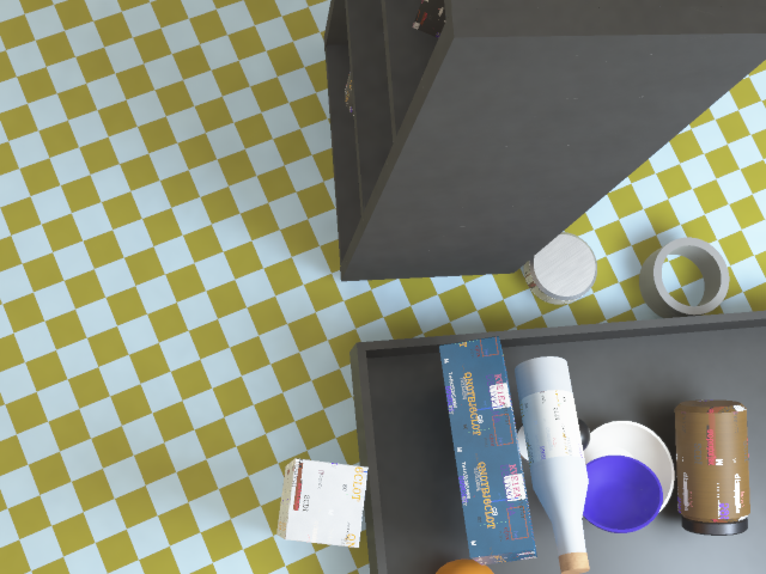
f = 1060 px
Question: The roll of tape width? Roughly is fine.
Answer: 11 cm or so.

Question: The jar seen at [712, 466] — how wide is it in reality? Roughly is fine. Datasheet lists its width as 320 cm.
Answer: It looks closer to 8 cm, so I'd double-check that 320 cm.

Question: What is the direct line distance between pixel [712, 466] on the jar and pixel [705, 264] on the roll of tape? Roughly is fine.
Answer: It's about 26 cm.

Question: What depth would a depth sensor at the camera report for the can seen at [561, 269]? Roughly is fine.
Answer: That's 128 cm.

